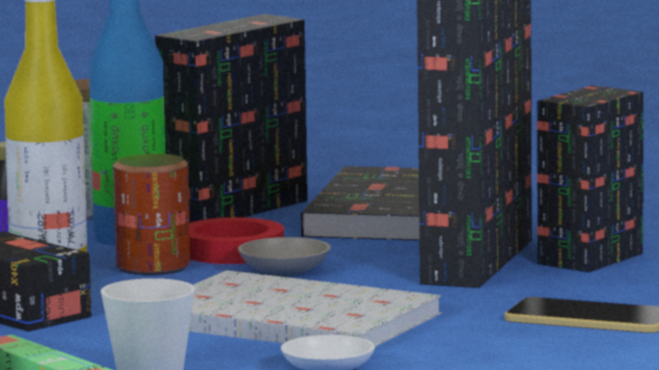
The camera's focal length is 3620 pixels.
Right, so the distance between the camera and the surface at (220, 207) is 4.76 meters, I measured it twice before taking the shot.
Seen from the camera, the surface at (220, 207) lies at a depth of 4.76 meters.
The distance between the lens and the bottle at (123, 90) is 4.6 meters.
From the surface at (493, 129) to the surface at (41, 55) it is 0.56 meters.
